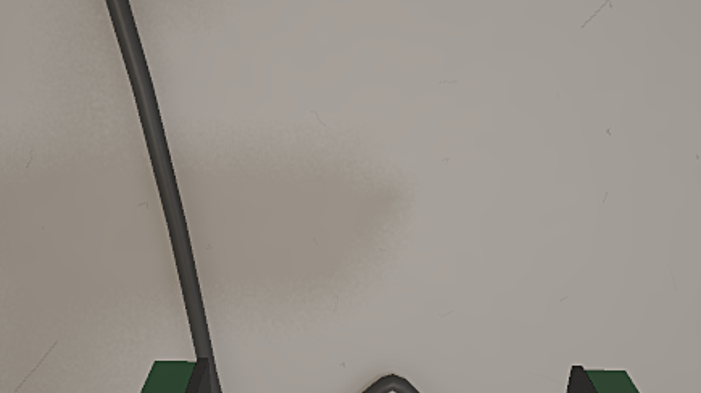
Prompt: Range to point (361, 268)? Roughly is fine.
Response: 24 cm

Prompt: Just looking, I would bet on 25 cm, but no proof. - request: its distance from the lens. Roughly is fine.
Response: 24 cm

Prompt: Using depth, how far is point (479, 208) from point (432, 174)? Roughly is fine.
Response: 2 cm

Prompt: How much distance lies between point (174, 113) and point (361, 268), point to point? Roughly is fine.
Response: 9 cm

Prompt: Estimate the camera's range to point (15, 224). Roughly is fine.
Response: 23 cm

